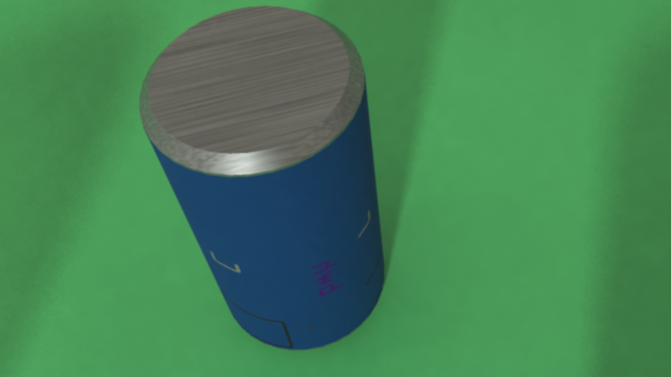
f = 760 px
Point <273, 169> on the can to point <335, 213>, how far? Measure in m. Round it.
Around 0.04 meters.
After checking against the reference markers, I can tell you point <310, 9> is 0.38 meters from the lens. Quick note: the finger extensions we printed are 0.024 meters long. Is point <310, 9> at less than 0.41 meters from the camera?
yes
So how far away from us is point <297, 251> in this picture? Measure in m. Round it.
0.22 meters from the camera.
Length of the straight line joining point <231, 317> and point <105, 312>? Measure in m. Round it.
I get 0.05 meters.
